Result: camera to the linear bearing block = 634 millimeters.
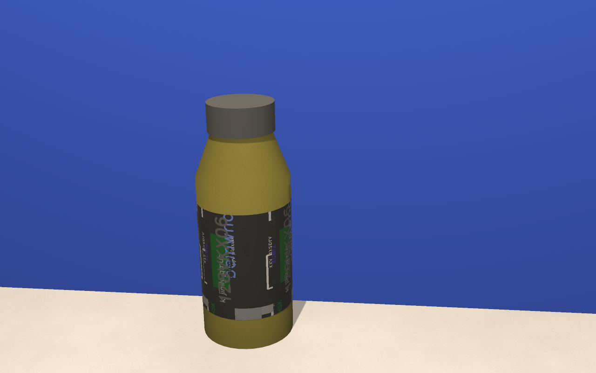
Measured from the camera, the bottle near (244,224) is 294 millimeters away.
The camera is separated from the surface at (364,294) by 642 millimeters.
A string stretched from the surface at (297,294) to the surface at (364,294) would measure 63 millimeters.
